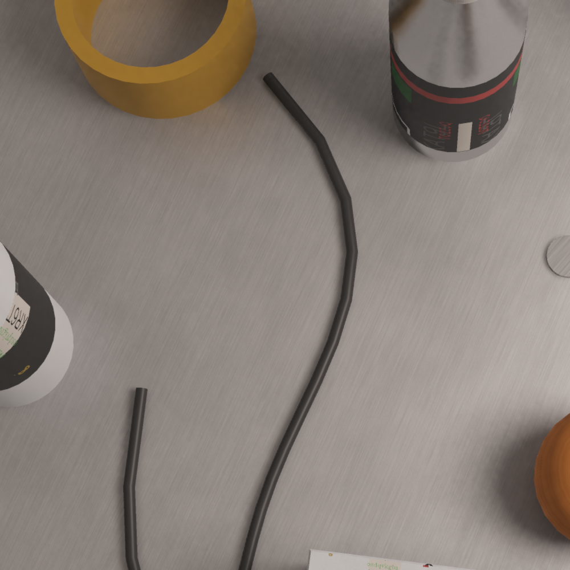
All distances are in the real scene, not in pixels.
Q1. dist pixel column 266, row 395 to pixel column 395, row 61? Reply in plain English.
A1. My estimate is 6.7 inches.

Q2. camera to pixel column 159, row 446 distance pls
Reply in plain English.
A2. Maybe 29.7 inches.

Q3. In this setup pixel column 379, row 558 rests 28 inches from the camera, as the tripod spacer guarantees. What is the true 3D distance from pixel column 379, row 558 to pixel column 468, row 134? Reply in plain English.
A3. It comes to 8.8 inches.

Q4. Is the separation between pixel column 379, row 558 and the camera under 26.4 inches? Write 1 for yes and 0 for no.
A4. 0

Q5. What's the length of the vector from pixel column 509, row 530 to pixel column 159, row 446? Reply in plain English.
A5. Straight line: 7.2 inches.

